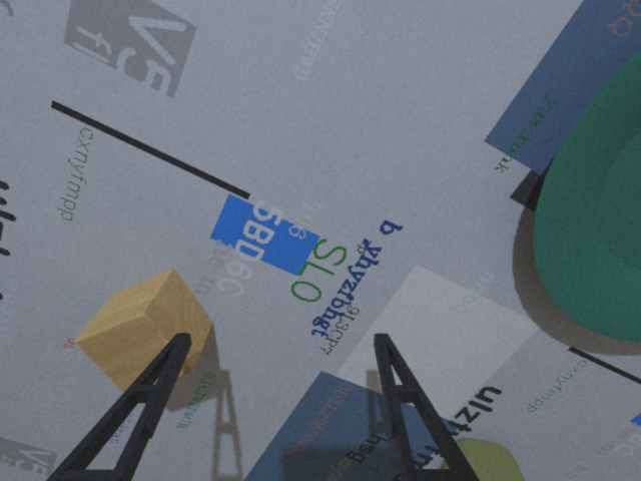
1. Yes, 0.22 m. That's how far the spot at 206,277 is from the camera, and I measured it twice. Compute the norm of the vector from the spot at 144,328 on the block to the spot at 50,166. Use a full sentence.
From the spot at 144,328 on the block to the spot at 50,166 it is 0.095 m.
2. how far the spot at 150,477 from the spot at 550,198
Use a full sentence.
The segment joining the spot at 150,477 and the spot at 550,198 has a length of 0.35 m.
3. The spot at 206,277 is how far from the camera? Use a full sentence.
The spot at 206,277 has a depth from the camera of 0.22 m.
